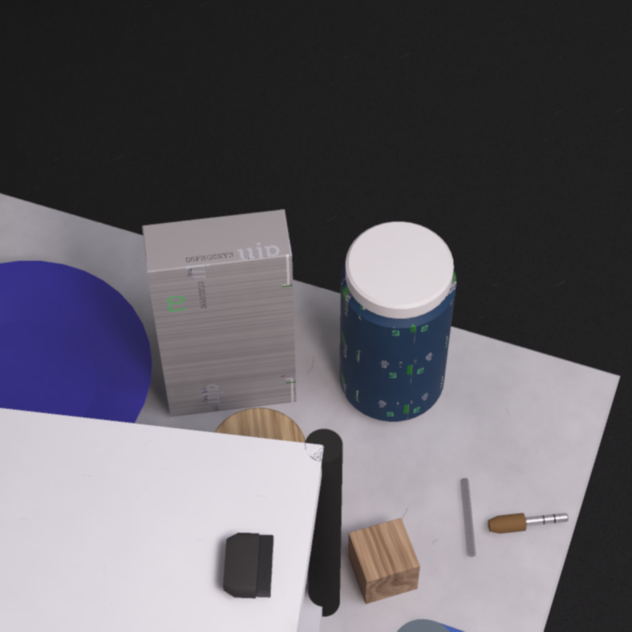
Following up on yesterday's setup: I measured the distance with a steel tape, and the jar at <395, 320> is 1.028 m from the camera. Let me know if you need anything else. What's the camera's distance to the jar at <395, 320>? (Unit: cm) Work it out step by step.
Depth ≈ 102.8 cm (given)
So the depth is 102.8 cm.
